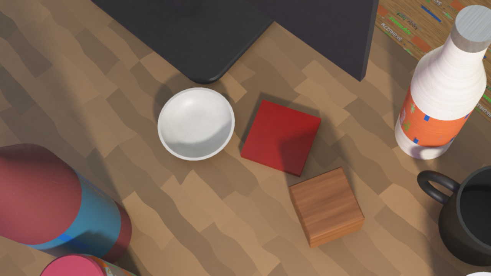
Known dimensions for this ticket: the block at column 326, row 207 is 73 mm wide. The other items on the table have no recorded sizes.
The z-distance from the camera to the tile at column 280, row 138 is 836 mm.
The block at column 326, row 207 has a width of 73 mm.
